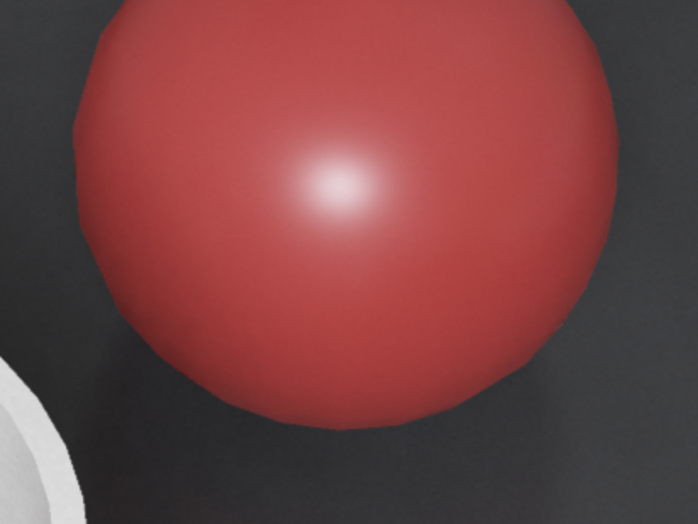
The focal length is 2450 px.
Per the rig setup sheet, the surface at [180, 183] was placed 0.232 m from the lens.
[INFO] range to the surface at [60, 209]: 0.283 m
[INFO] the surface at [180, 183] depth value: 0.232 m
